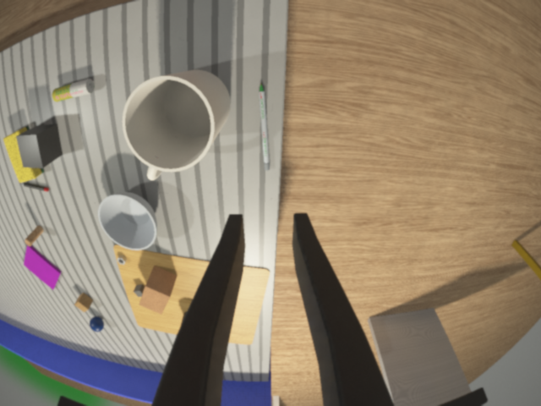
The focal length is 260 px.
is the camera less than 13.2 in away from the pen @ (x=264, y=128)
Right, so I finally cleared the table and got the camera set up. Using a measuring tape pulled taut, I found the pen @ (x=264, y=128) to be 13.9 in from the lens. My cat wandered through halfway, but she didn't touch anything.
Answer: no
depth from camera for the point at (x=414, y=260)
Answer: 56.9 in
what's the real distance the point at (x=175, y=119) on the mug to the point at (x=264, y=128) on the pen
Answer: 5 in
